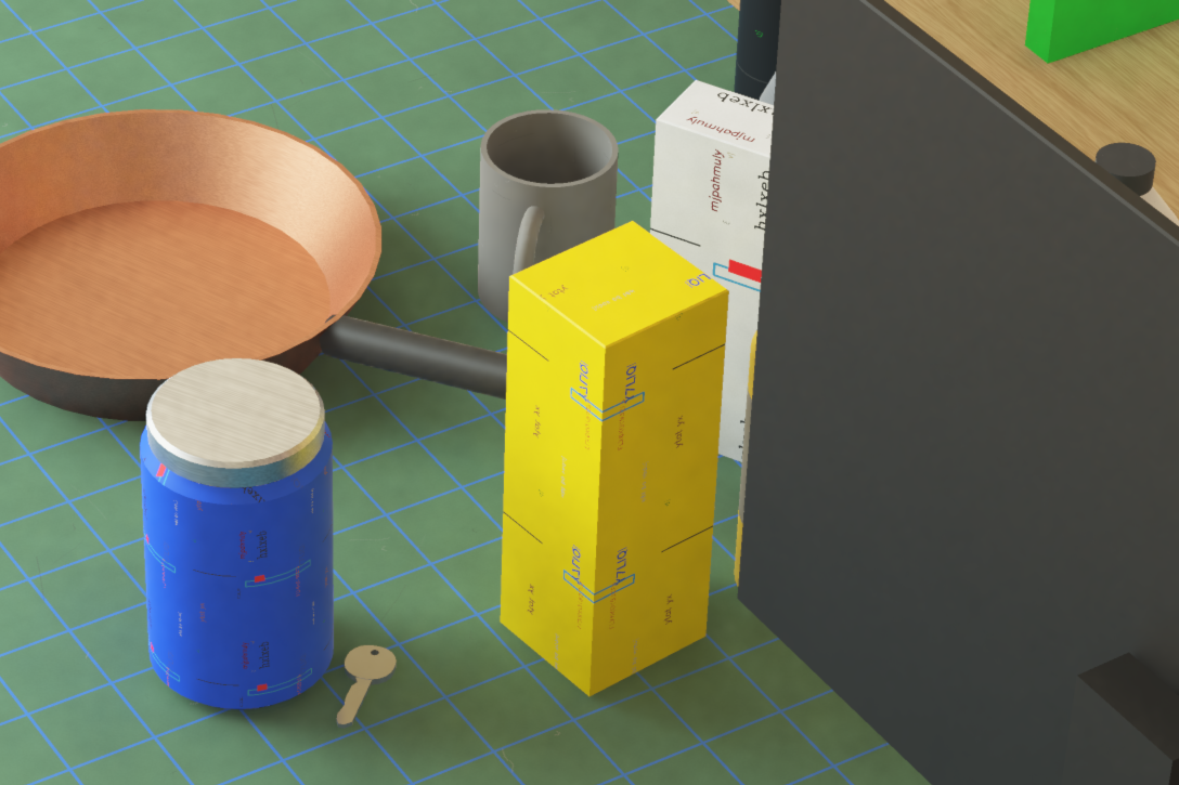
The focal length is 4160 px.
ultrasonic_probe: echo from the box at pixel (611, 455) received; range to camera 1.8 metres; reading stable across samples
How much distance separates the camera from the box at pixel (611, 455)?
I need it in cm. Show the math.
Depth = 180.0 cm (given)
There's nothing to calculate: the depth is 180.0 cm.
